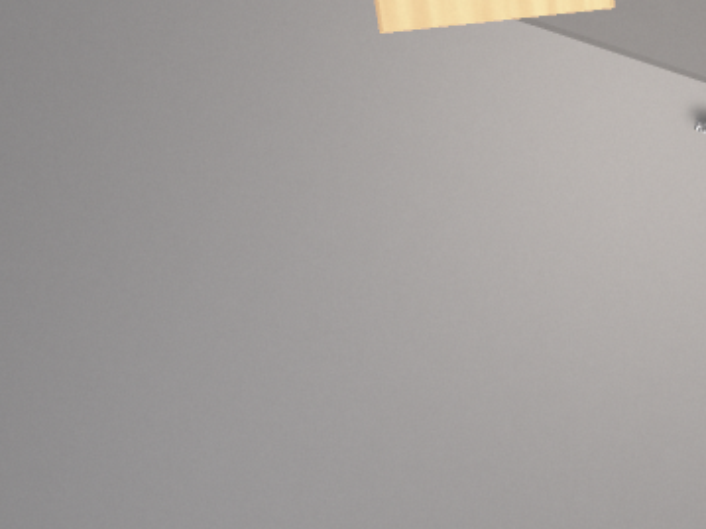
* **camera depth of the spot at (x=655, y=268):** 0.398 m
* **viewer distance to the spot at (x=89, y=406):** 0.431 m
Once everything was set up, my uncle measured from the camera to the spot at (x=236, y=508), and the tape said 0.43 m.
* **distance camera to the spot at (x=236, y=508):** 0.43 m
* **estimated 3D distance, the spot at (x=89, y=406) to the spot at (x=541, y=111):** 0.149 m
